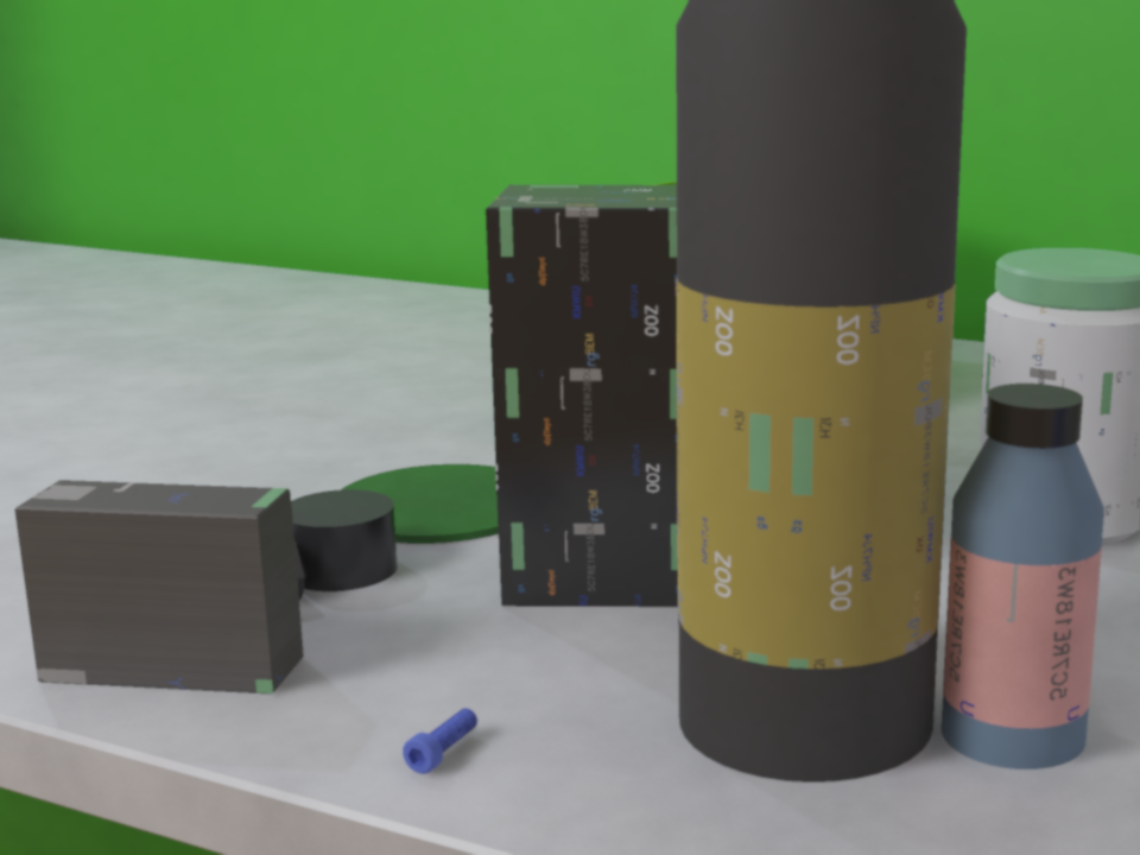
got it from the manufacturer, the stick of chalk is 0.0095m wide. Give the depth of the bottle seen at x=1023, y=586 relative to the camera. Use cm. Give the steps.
Real size ≈ 4.7 cm
Endpoints: (949, 571), (1098, 581)
Apparent size = √((1098 − 949)² + (581 − 571)²) = 149 px
Focal length ≈ 1550 px
Depth = focal length × real size / apparent size = 1550 × 4.7 / 149 = 48.9 cm
